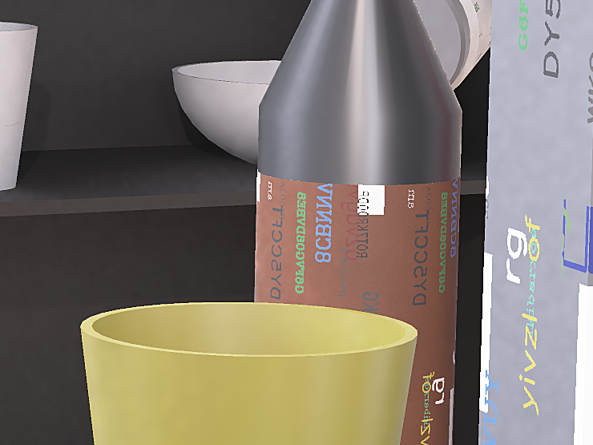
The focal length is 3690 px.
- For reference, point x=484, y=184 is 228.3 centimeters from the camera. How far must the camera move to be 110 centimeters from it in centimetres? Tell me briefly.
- Going by the figure you gave, it's 118.3 centimeters.
